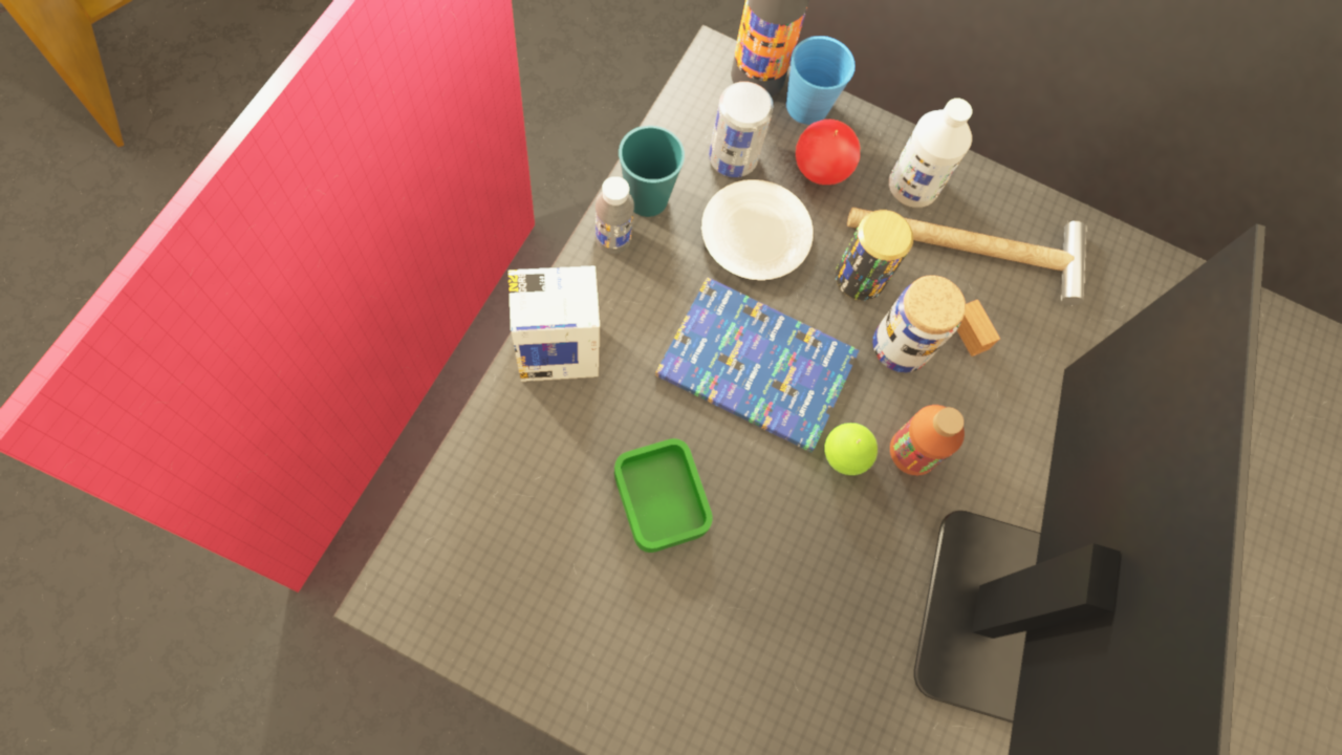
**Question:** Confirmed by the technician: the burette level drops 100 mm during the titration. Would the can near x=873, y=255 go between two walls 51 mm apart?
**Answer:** No.

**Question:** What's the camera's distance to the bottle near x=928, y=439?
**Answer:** The camera sees the bottle near x=928, y=439 at a depth of 1083 mm.

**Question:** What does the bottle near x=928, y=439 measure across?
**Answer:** The span of the bottle near x=928, y=439 from edge to edge is 57 mm.

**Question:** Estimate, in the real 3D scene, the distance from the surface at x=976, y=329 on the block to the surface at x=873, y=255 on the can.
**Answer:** In the real scene, the surface at x=976, y=329 on the block and the surface at x=873, y=255 on the can are separated by 178 mm, point to point.

